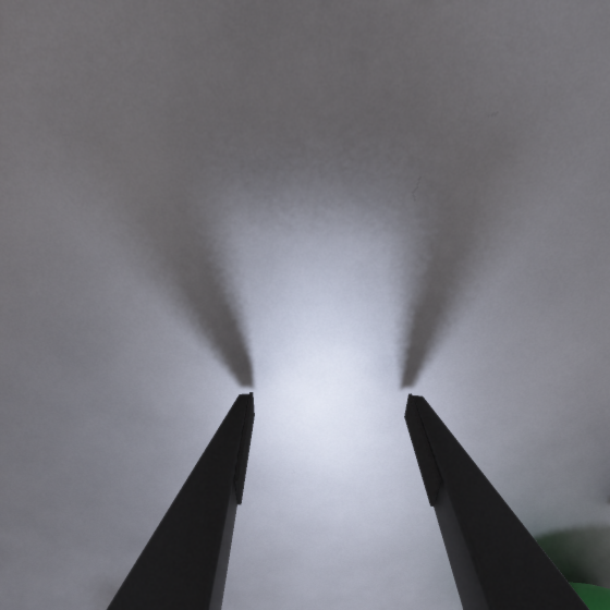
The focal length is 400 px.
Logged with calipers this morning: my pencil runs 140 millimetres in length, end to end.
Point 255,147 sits 108 millimetres from the camera.
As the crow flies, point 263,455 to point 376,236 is 102 millimetres.
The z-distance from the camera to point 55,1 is 93 millimetres.
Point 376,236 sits 120 millimetres from the camera.
